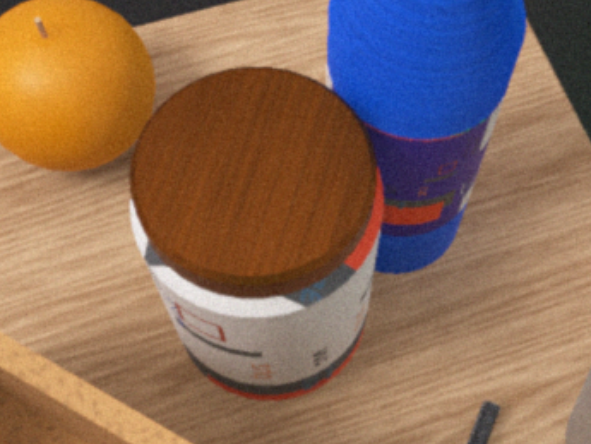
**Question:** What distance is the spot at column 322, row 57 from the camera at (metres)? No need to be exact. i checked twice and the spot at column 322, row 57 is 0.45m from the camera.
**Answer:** 0.45

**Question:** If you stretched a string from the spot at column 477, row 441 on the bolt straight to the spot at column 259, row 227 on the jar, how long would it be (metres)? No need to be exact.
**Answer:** 0.15

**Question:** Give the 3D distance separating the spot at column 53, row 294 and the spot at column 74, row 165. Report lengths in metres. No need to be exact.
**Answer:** 0.06

